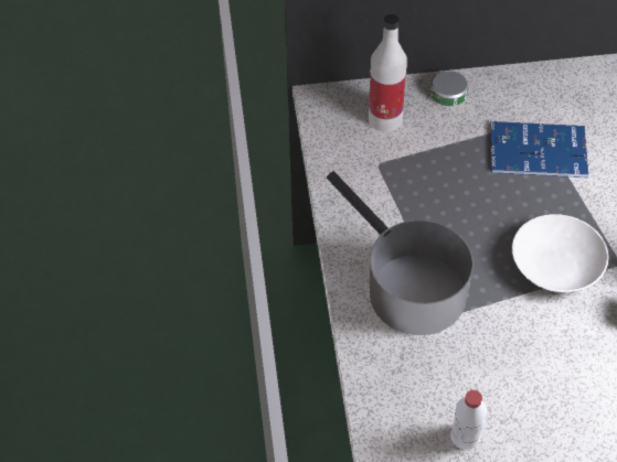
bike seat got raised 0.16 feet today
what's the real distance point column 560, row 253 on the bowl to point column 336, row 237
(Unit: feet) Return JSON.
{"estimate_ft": 1.5}

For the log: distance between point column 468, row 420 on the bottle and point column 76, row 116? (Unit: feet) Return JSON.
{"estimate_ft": 6.1}

